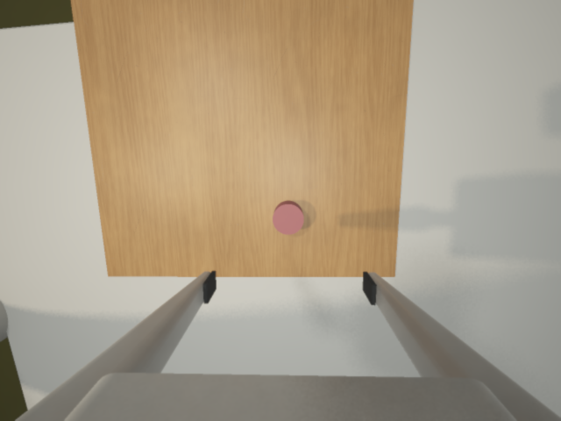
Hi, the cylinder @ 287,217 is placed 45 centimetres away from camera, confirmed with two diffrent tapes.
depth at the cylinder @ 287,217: 45 centimetres
